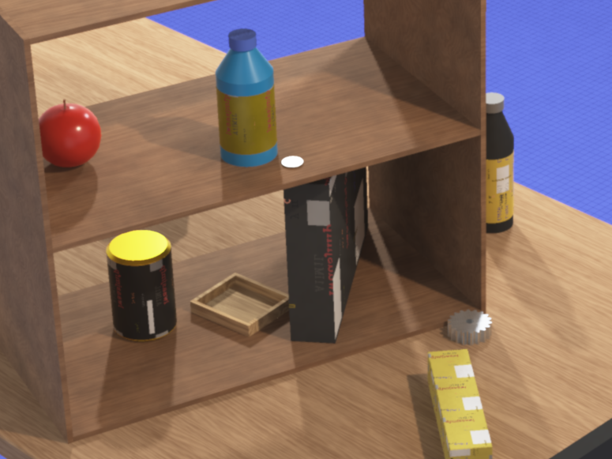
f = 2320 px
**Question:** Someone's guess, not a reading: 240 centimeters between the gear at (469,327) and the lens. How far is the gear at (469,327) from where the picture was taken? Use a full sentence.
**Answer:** The gear at (469,327) sits 266 centimeters from the camera.

